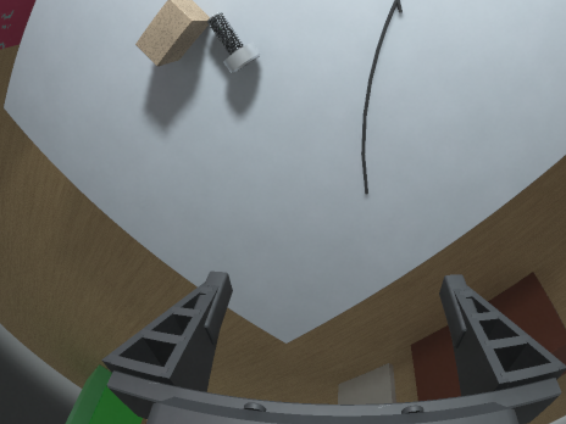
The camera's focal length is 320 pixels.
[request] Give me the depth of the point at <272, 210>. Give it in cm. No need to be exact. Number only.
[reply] 44
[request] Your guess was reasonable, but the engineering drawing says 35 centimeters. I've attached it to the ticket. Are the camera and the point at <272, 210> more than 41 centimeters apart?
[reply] no
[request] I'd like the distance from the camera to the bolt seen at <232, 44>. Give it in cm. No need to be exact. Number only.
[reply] 24
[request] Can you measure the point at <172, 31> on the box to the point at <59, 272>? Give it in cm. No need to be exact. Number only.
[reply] 164
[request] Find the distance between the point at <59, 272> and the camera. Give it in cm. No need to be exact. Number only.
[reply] 138
